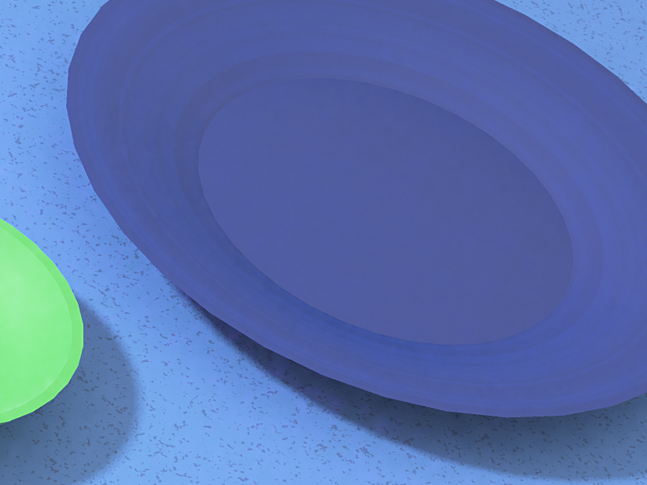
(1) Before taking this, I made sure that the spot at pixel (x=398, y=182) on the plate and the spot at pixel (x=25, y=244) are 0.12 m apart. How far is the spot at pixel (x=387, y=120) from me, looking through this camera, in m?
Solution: 0.961 m
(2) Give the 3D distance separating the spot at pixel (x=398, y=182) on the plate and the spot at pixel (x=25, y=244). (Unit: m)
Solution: 0.12 m
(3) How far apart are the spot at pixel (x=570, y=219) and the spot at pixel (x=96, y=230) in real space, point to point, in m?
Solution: 0.127 m
